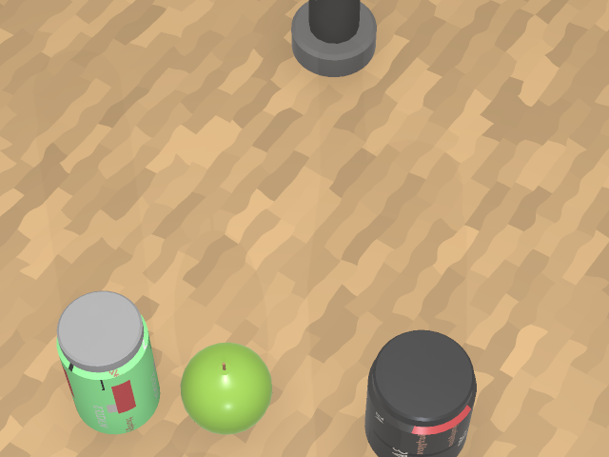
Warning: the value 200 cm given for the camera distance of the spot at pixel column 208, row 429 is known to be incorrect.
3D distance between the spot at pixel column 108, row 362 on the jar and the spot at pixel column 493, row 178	44.8 cm
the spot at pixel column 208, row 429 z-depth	119.9 cm
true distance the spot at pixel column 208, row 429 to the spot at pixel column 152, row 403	5.8 cm
